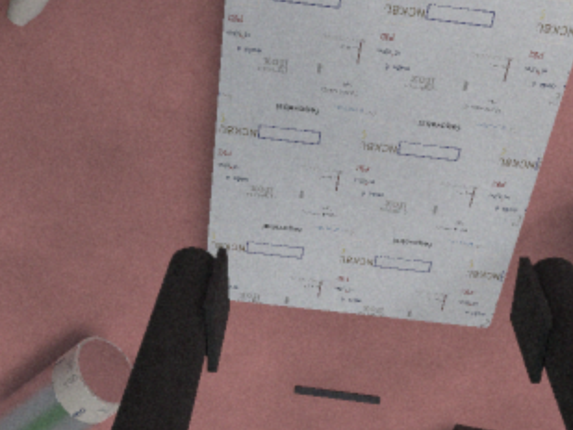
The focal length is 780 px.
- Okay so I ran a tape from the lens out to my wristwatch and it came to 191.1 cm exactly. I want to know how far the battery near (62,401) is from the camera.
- The depth of the battery near (62,401) is 32.2 cm.
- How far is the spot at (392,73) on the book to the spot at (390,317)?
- Measured in 3D, the distance from the spot at (392,73) on the book to the spot at (390,317) is 11.6 cm.
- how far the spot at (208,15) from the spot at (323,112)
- Taking depth into account, the spot at (208,15) and the spot at (323,112) are 5.1 cm apart.
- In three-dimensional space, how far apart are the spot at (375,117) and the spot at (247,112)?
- Taking depth into account, the spot at (375,117) and the spot at (247,112) are 4.5 cm apart.
